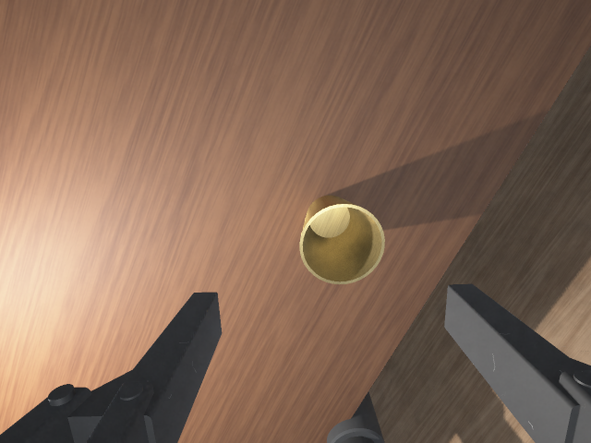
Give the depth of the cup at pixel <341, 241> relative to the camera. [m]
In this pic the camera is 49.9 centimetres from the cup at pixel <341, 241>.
0.499m.
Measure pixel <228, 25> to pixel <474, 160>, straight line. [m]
0.411m.
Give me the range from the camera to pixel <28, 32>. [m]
0.432m.
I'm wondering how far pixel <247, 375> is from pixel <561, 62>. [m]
0.713m.
